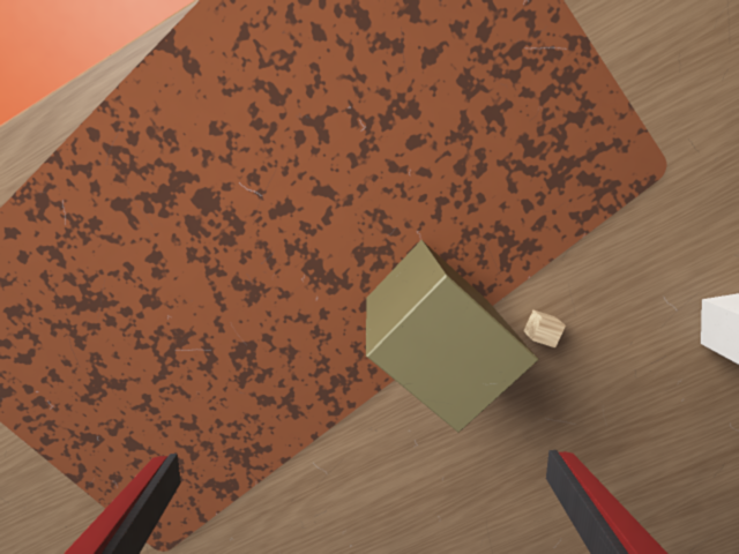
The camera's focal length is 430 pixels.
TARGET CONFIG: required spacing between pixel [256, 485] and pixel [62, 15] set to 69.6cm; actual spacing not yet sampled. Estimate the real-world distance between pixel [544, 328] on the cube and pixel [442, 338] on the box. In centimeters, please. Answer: 11.6cm
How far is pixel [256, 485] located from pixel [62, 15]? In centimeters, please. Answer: 95.7cm
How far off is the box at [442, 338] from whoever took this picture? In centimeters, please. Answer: 20.2cm
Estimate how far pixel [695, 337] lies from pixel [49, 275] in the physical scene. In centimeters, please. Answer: 45.1cm
